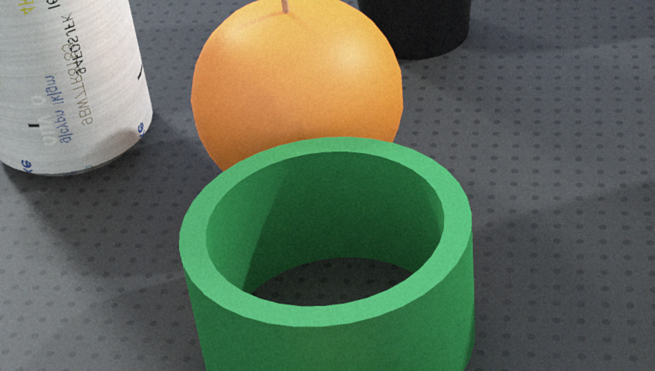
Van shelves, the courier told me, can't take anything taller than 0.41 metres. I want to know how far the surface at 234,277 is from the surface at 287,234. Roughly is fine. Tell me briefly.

Straight-line distance, the surface at 234,277 to the surface at 287,234: 0.03 metres.

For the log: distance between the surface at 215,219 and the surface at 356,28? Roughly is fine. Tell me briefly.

Between the surface at 215,219 and the surface at 356,28, the distance is 0.09 metres.

